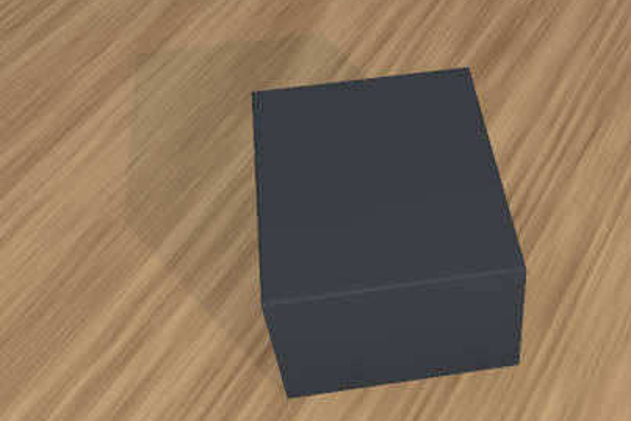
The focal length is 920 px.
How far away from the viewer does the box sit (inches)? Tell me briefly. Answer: The distance between the lens and the box is 9.8 inches.
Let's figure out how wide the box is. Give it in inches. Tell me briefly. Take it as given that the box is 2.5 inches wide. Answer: The width across the box works out to 2.5 inches.
